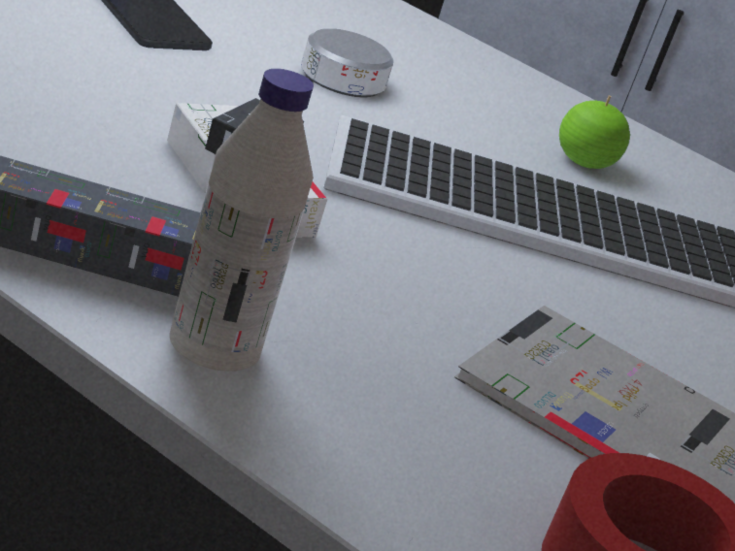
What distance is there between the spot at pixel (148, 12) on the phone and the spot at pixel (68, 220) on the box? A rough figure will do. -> 47 centimetres
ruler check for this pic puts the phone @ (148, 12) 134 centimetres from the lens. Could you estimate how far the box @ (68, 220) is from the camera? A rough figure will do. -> 92 centimetres
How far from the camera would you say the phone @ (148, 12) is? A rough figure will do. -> 134 centimetres
